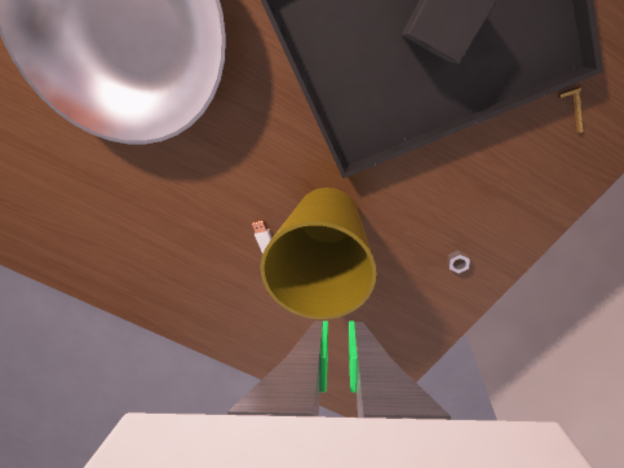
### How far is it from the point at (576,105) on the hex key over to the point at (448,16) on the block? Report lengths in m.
0.144

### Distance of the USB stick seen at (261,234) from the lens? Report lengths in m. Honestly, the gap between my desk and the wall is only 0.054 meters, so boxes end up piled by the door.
0.385

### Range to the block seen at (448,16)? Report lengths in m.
0.244

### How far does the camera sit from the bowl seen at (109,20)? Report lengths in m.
0.31

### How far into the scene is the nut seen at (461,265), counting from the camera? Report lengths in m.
0.38

